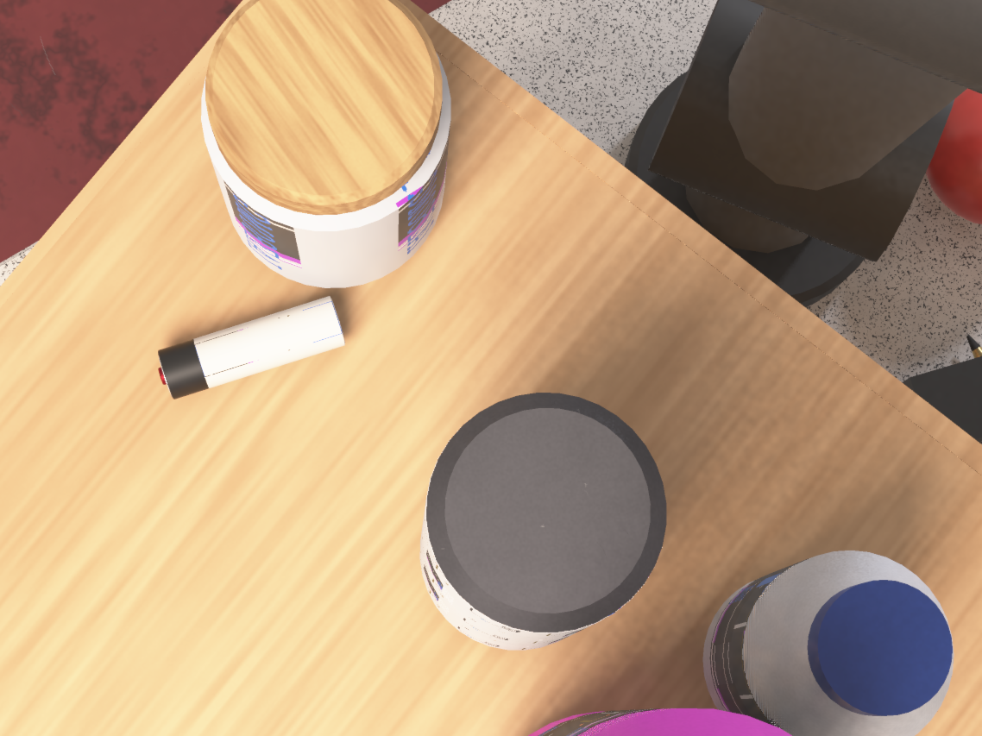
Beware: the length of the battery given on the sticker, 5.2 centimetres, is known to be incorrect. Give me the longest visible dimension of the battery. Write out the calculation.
Depth ≈ 62.8 cm
Opposite edges: (160, 376), (338, 320)
Span in the image = √((338 − 160)² + (376 − 320)²) = 187 px
Focal length ≈ 2310 px
Real span = depth × span in the image ÷ focal length = 62.8 × 187 ÷ 2310 = 5.1 cm
